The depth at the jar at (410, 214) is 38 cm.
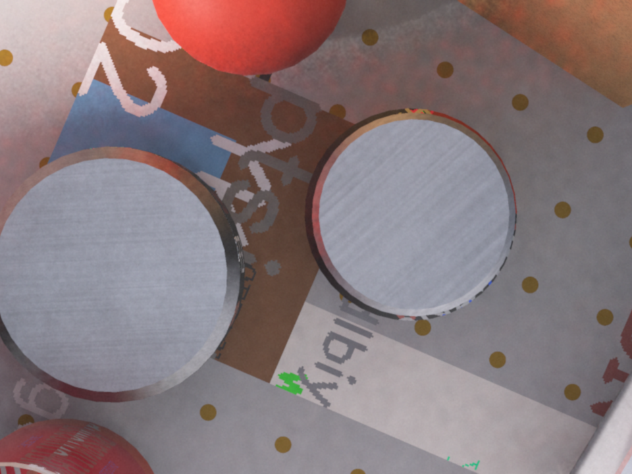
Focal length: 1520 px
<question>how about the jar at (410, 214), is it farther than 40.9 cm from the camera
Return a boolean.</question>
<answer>false</answer>
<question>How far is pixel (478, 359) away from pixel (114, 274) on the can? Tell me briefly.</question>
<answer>11.6 cm</answer>
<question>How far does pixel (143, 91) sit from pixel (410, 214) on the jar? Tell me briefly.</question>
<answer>I get 12.5 cm.</answer>
